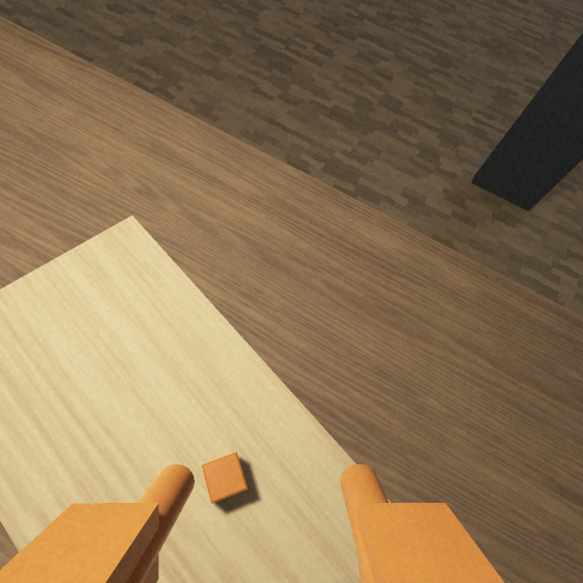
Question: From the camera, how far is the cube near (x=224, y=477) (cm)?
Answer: approximately 28.7 cm

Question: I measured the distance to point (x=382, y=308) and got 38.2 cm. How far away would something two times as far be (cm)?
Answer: 76.4 cm

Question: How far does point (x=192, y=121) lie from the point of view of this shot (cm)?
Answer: approximately 45.8 cm

